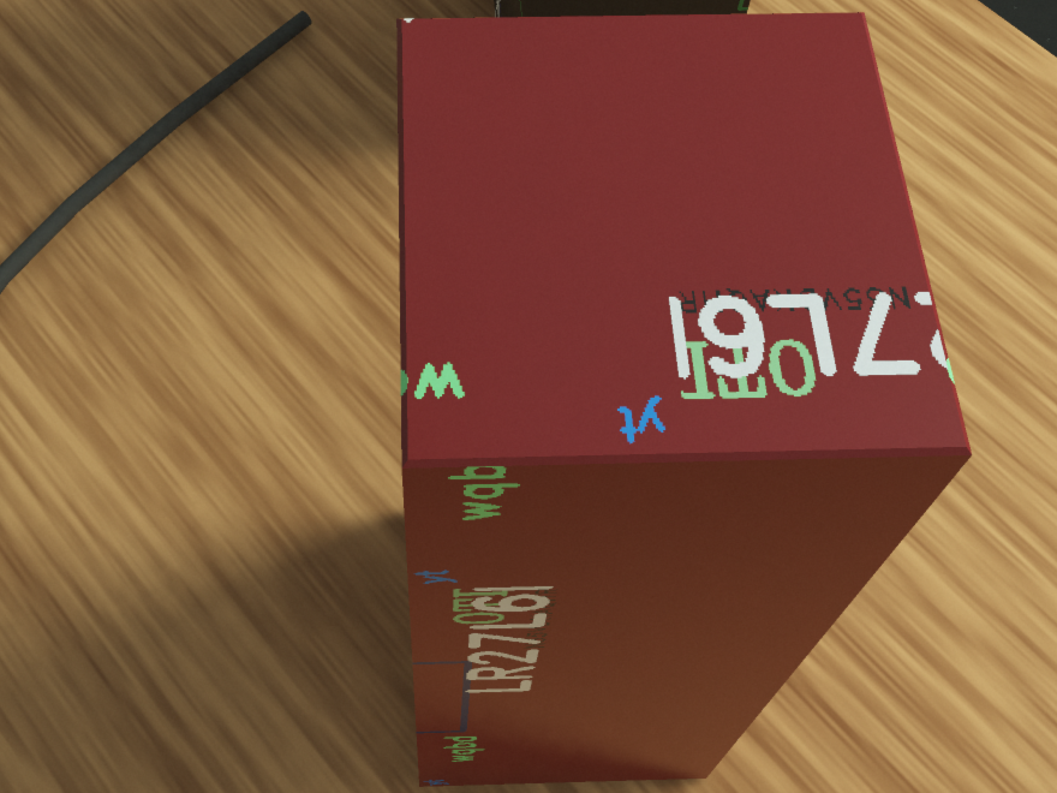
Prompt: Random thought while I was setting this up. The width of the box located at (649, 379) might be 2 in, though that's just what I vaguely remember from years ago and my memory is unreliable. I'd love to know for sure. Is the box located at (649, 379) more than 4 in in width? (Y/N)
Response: N

